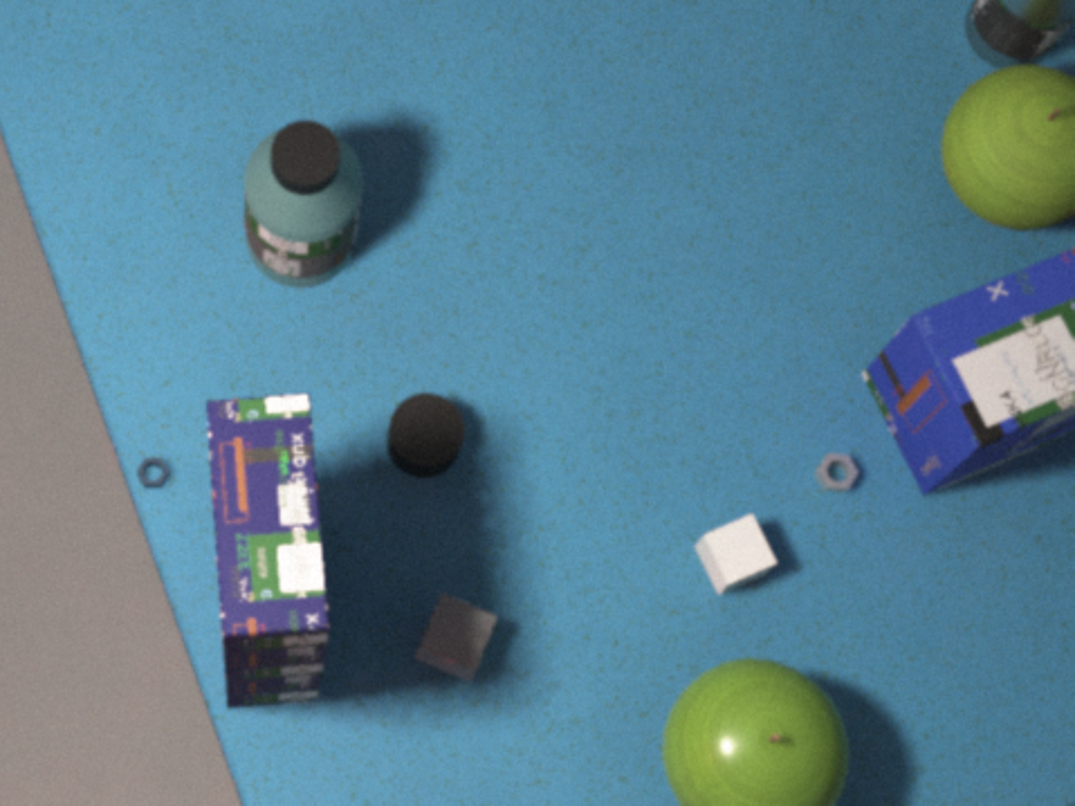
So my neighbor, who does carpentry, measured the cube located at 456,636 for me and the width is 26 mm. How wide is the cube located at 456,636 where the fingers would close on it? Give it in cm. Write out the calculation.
Real span = 2.6 cm, as given
There's nothing to calculate: the width is 2.6 cm.
